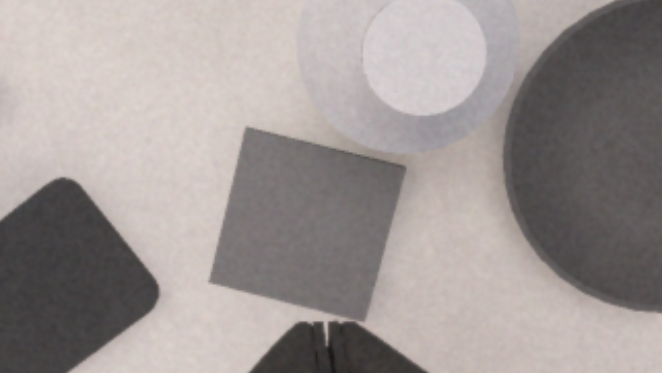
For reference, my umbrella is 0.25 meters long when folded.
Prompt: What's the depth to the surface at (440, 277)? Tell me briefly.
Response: The camera is 0.386 meters from the surface at (440, 277).

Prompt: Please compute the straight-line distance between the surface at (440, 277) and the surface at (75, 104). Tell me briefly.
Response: 0.178 meters

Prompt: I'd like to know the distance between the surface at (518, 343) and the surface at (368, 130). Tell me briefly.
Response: Looks like 0.178 meters.

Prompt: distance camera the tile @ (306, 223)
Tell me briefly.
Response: The depth is 0.374 meters.

